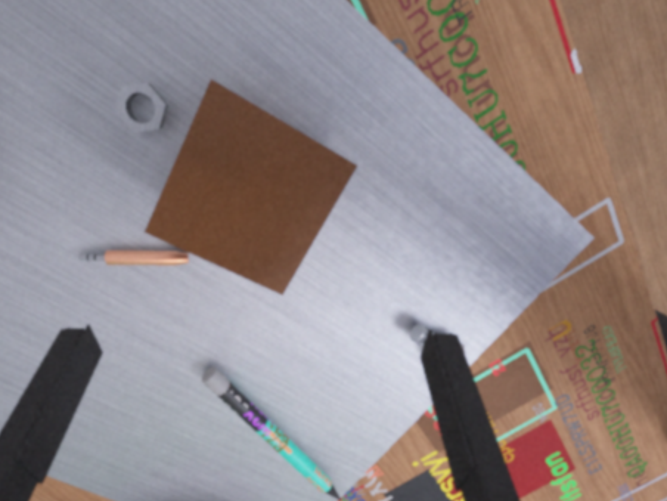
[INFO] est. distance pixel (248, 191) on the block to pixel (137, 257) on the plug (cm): 8.9
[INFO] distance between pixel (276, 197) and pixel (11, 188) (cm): 13.9
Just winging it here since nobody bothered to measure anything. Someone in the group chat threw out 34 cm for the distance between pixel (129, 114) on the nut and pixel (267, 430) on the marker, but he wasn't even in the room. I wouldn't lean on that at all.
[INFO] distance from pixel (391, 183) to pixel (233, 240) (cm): 10.3
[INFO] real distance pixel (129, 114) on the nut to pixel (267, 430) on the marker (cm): 19.5
